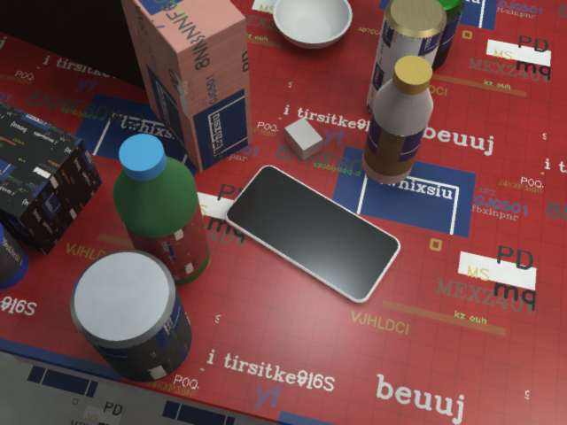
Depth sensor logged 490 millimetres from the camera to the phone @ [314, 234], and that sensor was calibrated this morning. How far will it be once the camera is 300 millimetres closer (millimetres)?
190
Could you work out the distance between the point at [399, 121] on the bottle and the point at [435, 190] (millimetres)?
94
